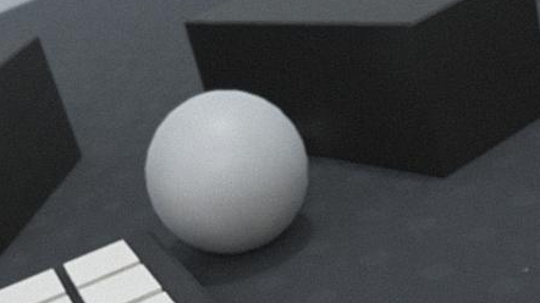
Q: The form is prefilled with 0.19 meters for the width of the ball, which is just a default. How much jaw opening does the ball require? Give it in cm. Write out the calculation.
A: Depth ≈ 25.5 cm
Opposite edges: (169, 115), (283, 229)
Span in pixels = sqrt((283 - 169)^2 + (229 - 115)^2) = 161 px
Focal length ≈ 1000 px
True span = depth * span in pixels / focal length = 25.5 * 161 / 1000 = 4.1 cm
